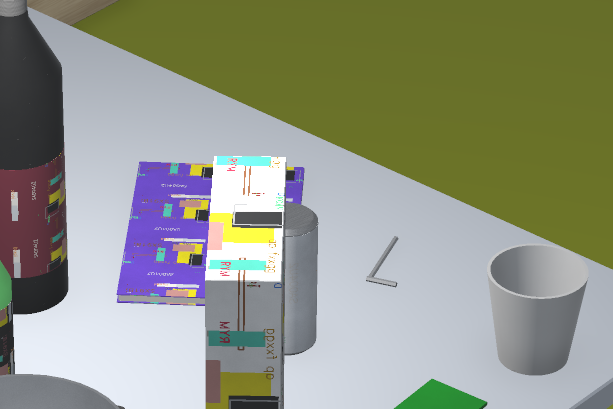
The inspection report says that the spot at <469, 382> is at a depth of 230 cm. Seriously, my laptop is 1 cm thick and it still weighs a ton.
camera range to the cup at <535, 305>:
227 cm
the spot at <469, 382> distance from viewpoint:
230 cm
